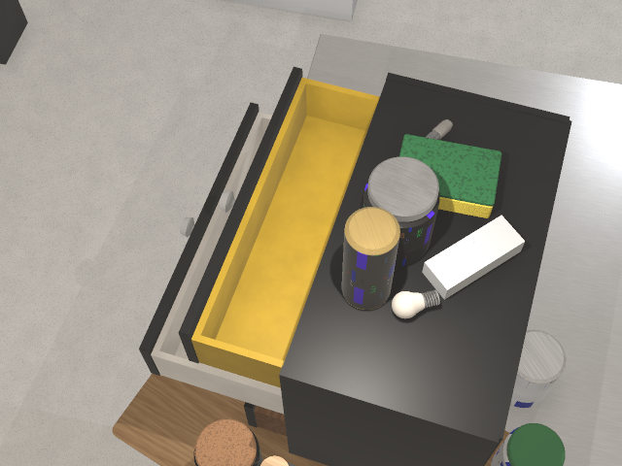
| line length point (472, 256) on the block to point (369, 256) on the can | 16.5 cm |
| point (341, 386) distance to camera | 86.2 cm |
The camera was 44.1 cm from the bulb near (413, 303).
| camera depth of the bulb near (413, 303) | 44.1 cm |
